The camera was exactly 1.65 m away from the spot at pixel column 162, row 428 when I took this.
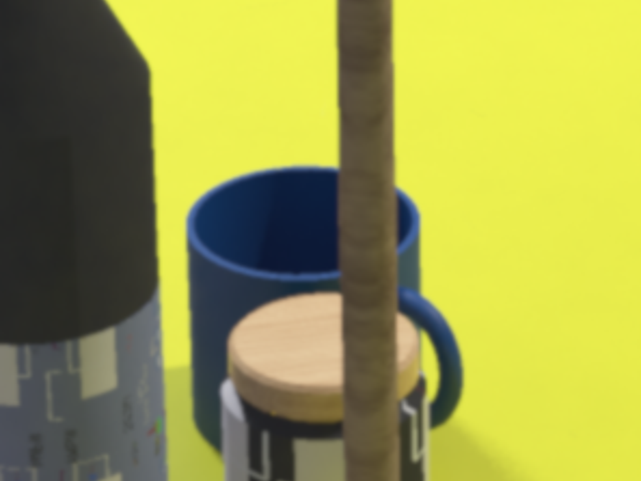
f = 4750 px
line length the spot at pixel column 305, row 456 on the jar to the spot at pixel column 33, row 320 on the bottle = 0.14 m
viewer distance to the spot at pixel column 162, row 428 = 1.65 m
